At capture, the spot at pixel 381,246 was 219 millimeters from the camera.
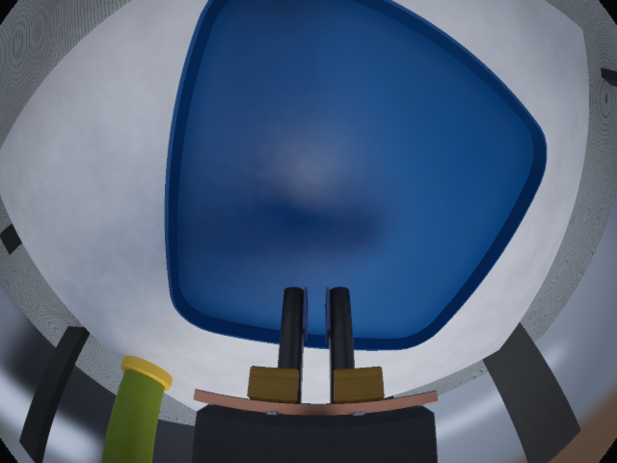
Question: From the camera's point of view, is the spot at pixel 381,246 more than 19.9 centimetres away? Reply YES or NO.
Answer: YES

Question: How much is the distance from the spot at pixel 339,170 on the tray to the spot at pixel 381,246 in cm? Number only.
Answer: 8.9

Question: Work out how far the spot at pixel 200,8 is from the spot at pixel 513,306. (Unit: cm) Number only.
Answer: 68

